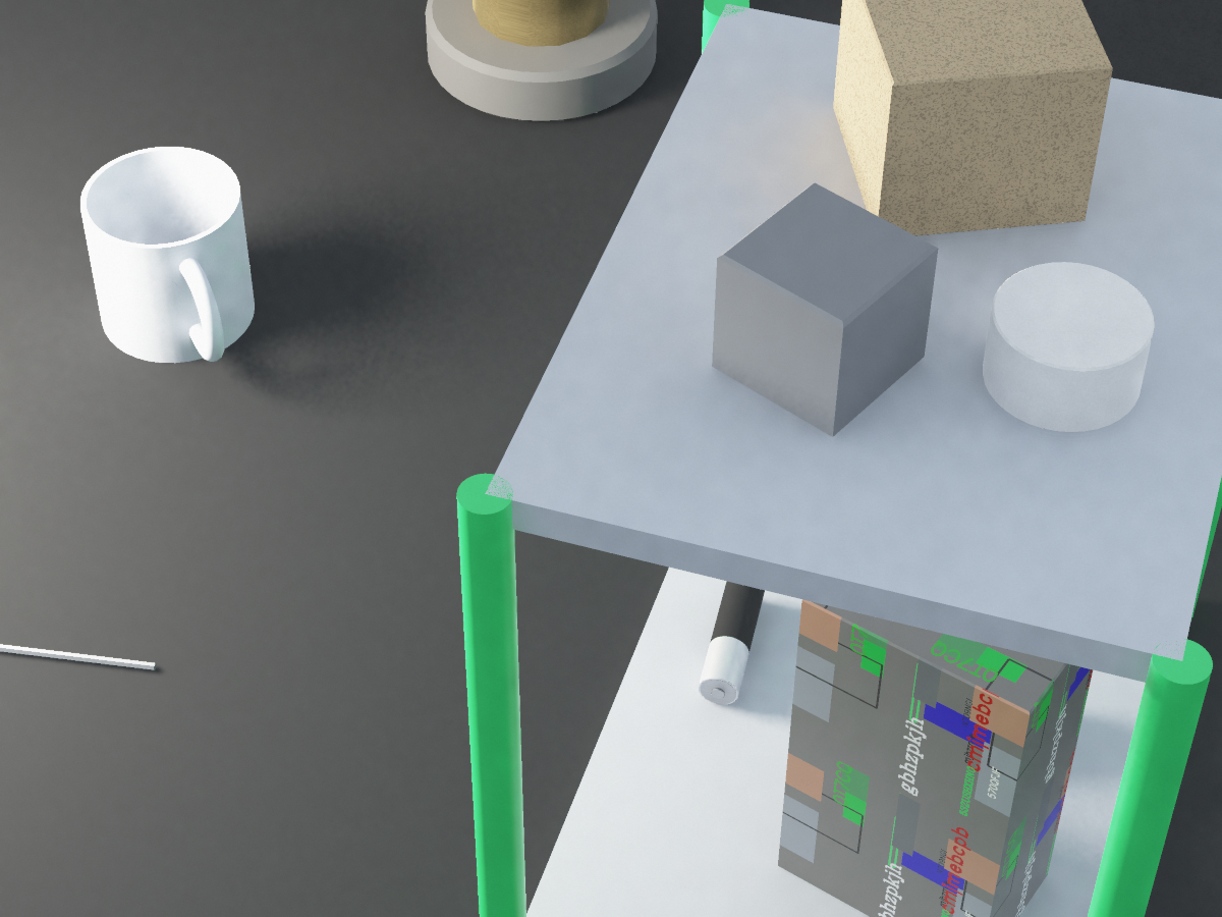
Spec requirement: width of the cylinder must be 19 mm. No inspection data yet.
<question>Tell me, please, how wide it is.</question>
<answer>The cylinder: about 53 mm.</answer>
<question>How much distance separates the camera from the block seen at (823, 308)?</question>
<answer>I'd estimate 820 mm.</answer>
